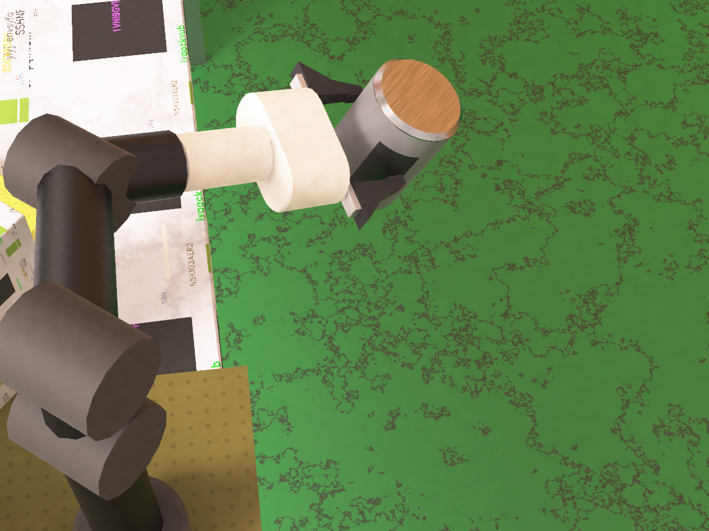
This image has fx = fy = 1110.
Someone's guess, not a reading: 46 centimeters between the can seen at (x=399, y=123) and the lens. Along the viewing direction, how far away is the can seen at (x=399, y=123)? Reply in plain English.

Around 80.1 centimeters.

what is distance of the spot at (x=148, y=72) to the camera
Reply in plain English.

About 106.1 centimeters.

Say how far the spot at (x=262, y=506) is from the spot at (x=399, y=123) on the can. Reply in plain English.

91.8 centimeters or so.

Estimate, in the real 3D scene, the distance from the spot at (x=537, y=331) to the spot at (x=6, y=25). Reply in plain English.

The distance is about 97.8 centimeters.

